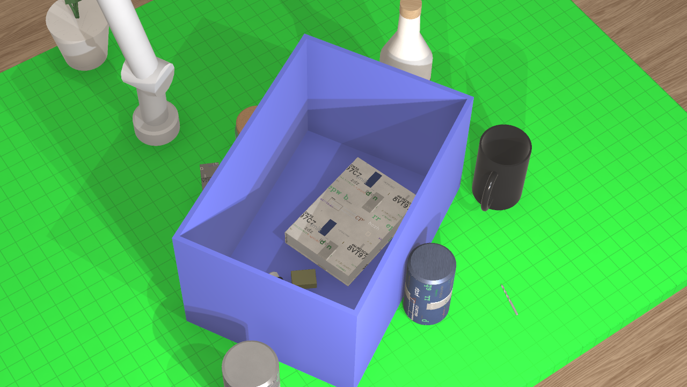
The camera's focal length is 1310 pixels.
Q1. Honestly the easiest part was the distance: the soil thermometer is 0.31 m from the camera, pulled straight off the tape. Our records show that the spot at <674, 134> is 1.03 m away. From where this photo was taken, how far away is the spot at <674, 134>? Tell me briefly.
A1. It's 1.03 m.

